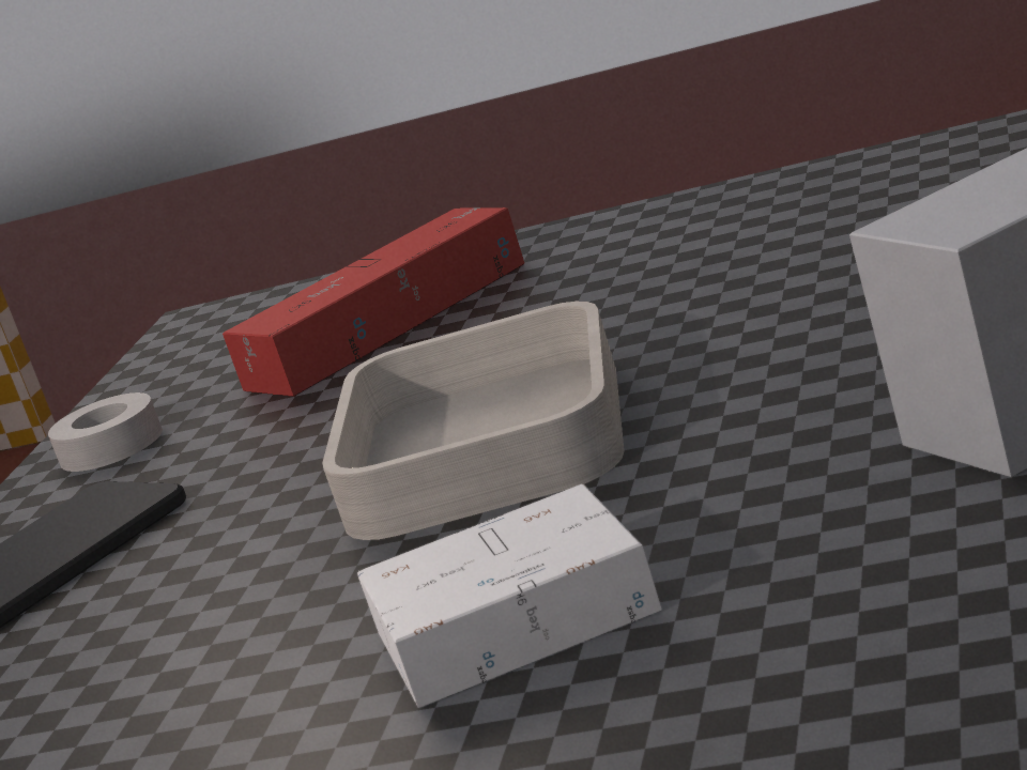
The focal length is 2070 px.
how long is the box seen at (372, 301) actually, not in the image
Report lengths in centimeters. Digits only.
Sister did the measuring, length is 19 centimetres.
19
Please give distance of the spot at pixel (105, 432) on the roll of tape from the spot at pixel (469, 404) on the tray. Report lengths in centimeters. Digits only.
21.5
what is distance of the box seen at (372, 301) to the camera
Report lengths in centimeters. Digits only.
116.3
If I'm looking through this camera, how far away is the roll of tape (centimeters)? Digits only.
111.1
